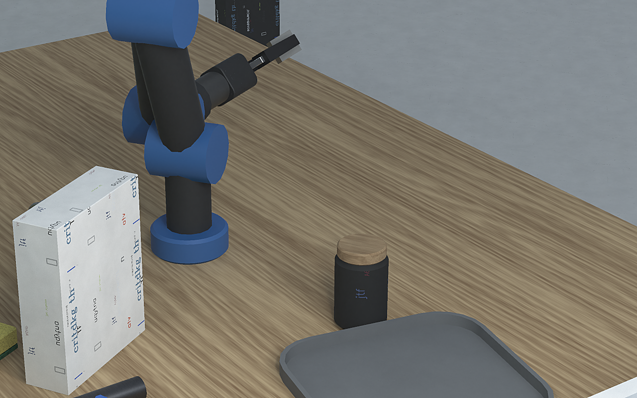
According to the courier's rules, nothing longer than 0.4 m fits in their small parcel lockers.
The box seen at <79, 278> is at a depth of 1.7 m.
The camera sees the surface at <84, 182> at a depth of 1.7 m.
